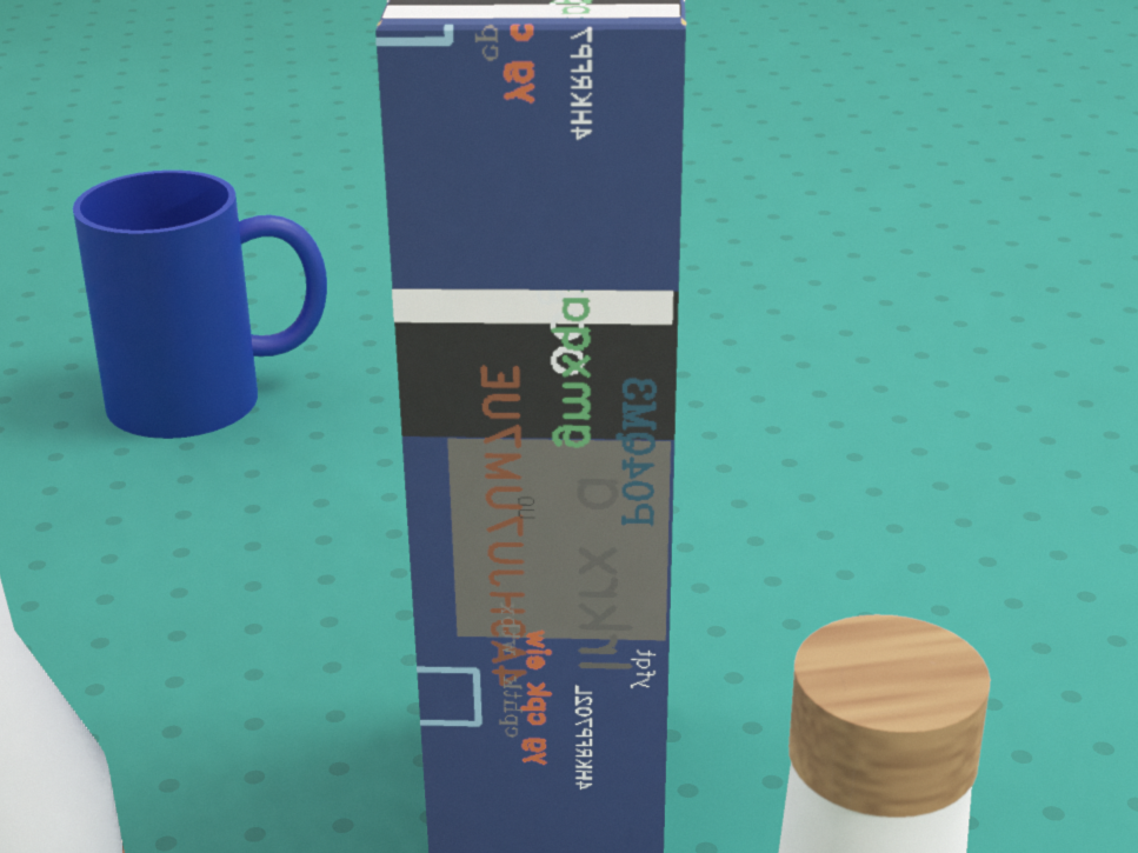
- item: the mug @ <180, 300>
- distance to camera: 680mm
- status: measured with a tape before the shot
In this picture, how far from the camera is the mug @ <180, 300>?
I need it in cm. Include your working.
Depth ≈ 68.0 cm, as given
Answer: 68.0 cm
